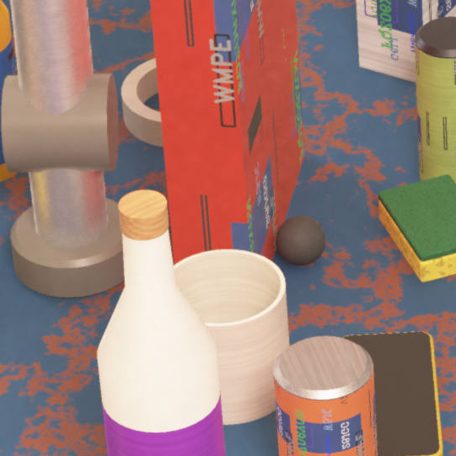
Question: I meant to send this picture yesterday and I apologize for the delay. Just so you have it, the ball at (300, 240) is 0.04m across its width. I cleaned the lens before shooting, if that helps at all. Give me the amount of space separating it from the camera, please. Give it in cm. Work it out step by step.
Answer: Real size: about 4.0 cm (given)
Edge pixels: (276, 240), (324, 240)
Apparent size = 324 - 276 = 48 px
Focal length: about 3520 px
Depth = focal length * real size / apparent size = 3520 * 4.0 / 48 = 293.3 cm
